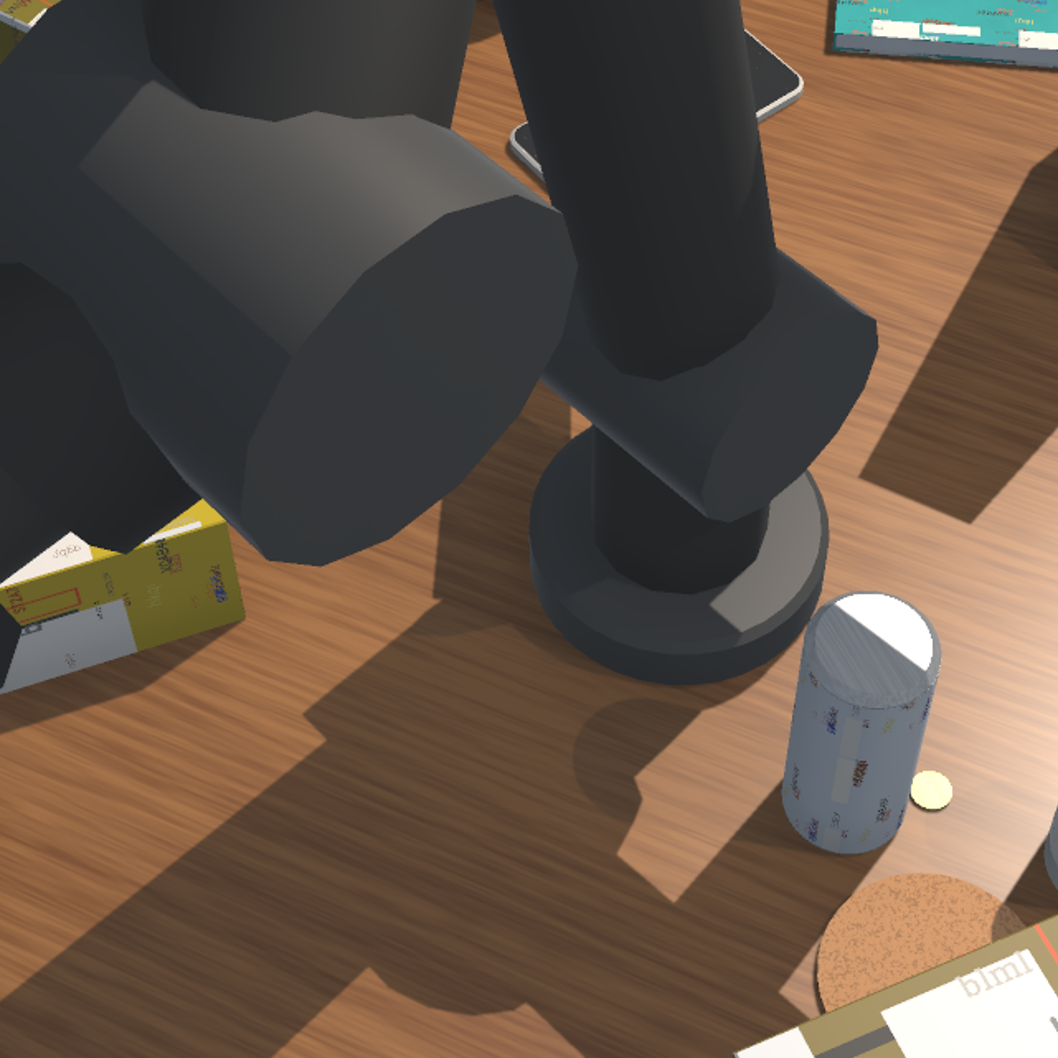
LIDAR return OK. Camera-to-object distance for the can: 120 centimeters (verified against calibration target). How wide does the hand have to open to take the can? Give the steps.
Distance ≈ 120.0 cm (your figure)
Edges: (794, 712), (923, 732)
Size in pixels = √((923 − 794)² + (732 − 712)²) = 131 px
Focal length ≈ 2380 px
Actual size = distance × size in pixels ÷ focal length = 120.0 × 131 ÷ 2380 = 6.6 cm
